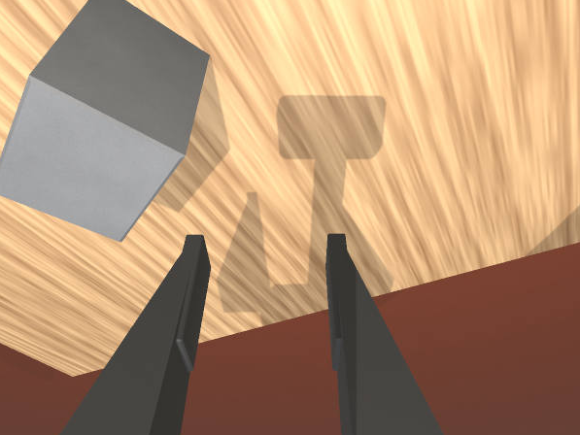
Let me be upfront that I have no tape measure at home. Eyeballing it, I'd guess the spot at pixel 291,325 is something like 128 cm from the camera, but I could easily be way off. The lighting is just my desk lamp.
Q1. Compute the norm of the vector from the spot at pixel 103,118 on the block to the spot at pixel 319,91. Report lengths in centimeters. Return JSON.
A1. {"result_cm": 12}

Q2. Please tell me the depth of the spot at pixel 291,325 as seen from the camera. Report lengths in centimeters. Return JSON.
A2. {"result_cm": 162}

